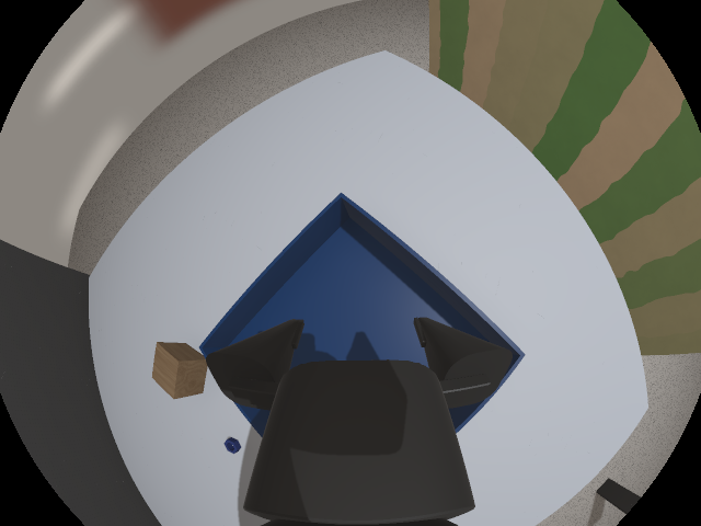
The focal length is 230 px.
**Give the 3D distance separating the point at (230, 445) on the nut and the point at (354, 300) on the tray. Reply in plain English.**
About 25.7 centimetres.

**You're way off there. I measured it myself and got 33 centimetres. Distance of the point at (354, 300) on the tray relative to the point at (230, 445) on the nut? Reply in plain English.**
The answer is 33 centimetres.

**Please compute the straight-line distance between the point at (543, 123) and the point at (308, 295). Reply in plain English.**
67.1 centimetres

